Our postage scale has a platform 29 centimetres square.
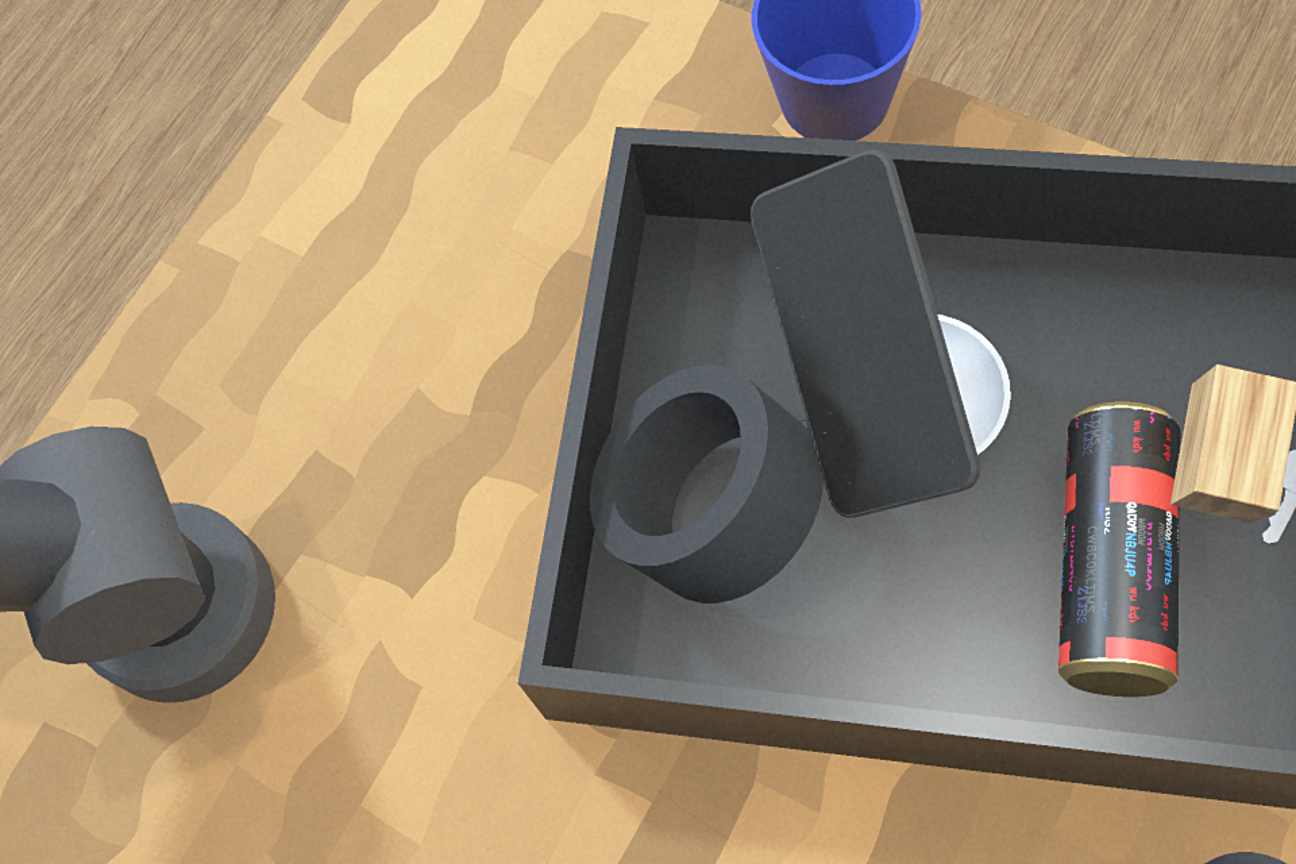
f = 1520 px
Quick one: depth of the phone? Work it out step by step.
Real size ≈ 16.0 cm
Edge pixels: (816, 172), (910, 503)
Size in pixels = √((910 - 816)² + (503 - 172)²) = 344 px
Depth = focal length · real size / size in pixels = 1520 · 16.0 / 344 = 70.7 cm
